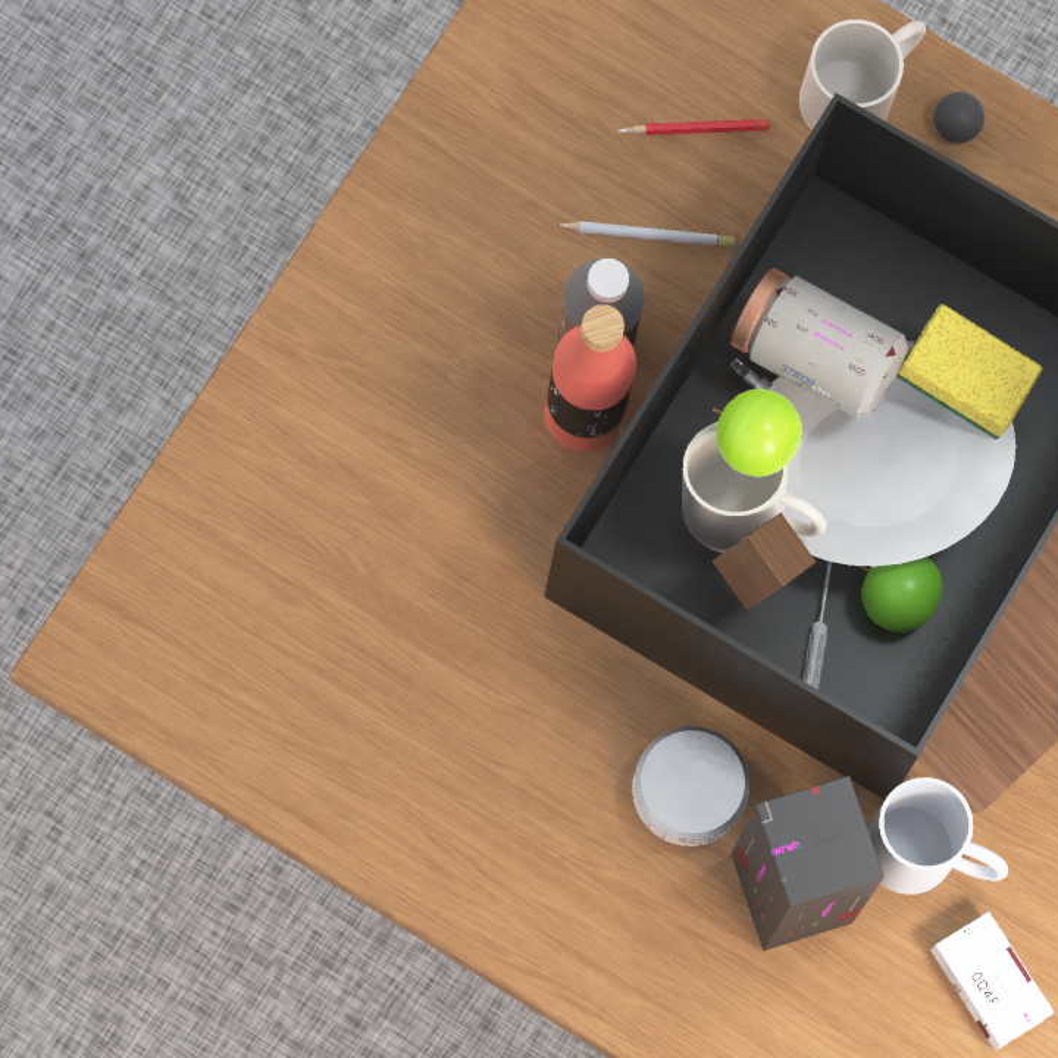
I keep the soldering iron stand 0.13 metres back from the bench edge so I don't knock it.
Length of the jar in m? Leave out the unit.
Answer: 0.12
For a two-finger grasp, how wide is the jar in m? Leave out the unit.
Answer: 0.07
